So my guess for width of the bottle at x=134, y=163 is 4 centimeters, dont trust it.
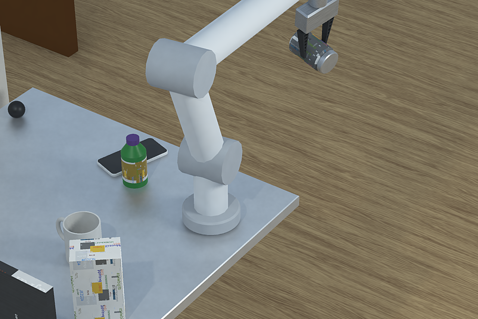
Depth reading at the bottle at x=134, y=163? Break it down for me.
True size ≈ 5.7 cm
Edge pixels: (121, 161), (146, 160)
Apparent size = √((146 − 121)² + (161 − 160)²) = 25 px
Focal length ≈ 1420 px
Depth = focal length × true size / apparent size = 1420 × 5.7 / 25 = 323.8 cm
